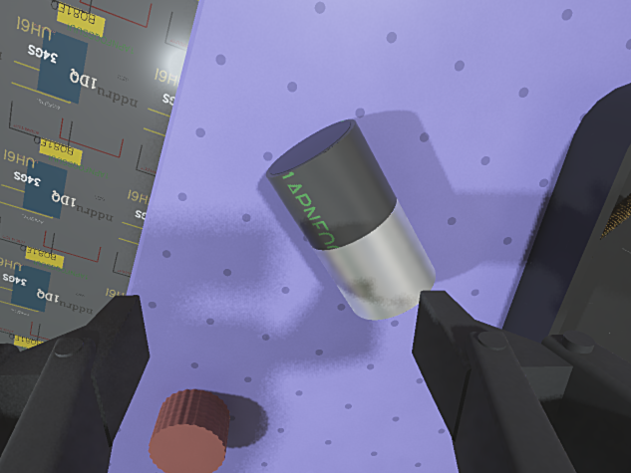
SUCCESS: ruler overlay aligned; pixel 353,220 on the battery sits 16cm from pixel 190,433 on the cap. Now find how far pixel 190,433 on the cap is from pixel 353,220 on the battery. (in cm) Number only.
16
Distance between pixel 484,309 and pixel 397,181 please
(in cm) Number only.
9.7
